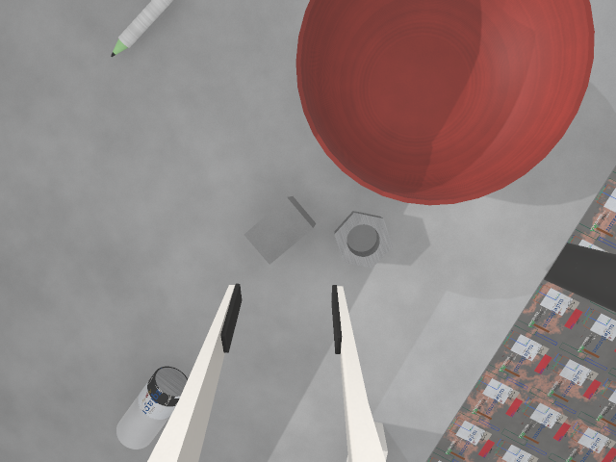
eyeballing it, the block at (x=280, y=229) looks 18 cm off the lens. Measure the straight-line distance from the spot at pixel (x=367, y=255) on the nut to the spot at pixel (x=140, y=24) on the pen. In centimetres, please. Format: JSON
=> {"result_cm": 24.8}
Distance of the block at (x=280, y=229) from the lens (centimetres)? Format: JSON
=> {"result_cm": 24.7}
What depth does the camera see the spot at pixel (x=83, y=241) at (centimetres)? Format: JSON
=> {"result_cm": 29.7}
